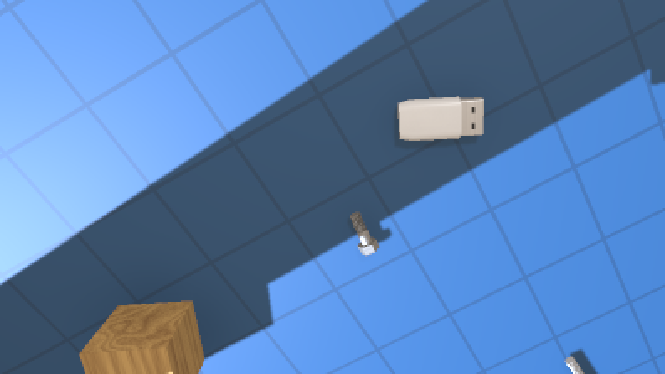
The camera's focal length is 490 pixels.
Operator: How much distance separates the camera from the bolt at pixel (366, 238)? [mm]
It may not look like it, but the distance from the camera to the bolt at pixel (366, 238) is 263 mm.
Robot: 263 mm.
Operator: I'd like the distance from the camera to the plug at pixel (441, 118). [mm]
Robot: Around 237 mm.
